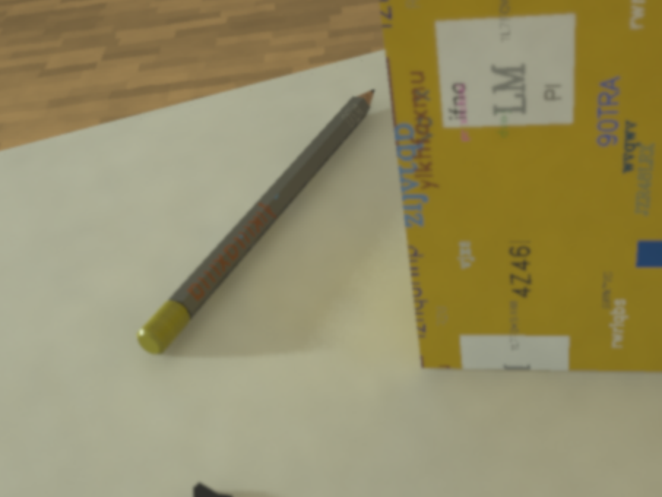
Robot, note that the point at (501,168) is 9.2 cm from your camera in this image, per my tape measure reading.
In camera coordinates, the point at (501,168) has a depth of 9.2 cm.
